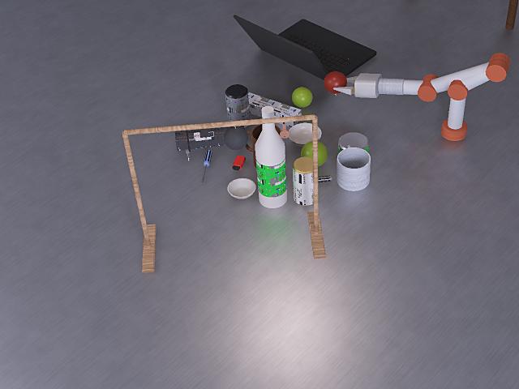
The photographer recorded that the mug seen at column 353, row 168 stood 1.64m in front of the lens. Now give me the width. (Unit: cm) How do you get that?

Distance from the camera ≈ 164.0 cm (your figure)
Edges: (337, 168), (370, 168)
Apparent size = 370 - 337 = 33 px
Focal length ≈ 850 px
Real size = distance from the camera × apparent size / focal length = 164.0 × 33 / 850 = 6.4 cm
